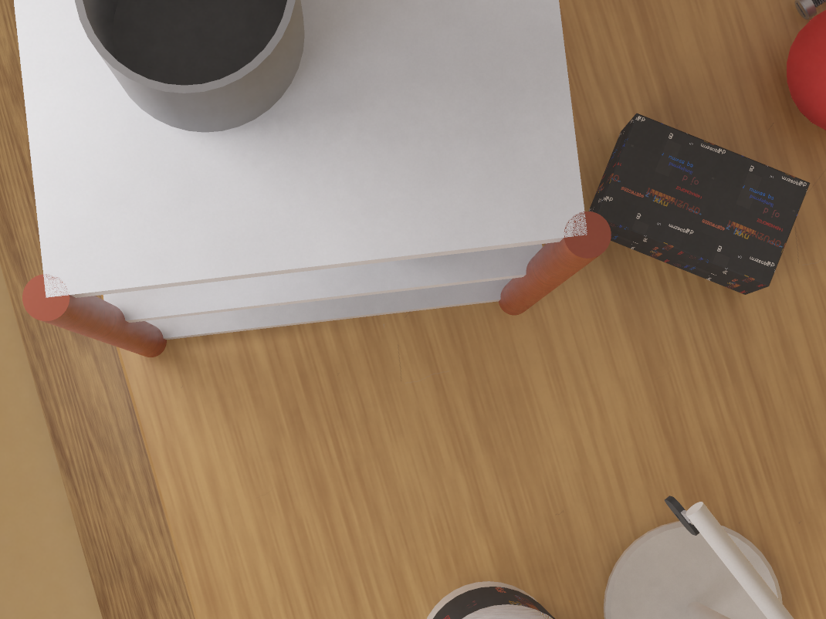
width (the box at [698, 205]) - 4.6 in.
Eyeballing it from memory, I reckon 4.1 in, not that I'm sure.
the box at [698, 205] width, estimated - 4.6 in.
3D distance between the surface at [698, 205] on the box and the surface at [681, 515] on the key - 12 in.
